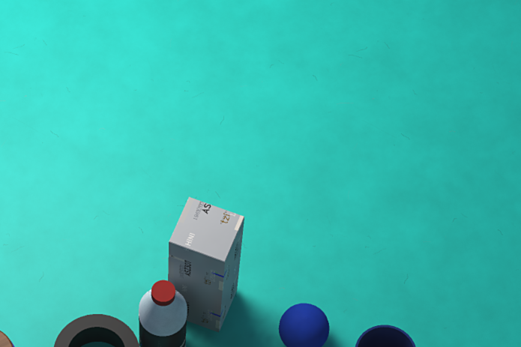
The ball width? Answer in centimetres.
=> It's about 6 cm across.
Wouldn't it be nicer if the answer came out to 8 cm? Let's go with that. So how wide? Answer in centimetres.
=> It measures about 6 cm.
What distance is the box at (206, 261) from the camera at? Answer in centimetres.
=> 226 cm or so.
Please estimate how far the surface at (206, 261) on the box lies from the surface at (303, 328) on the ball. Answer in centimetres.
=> About 19 cm.
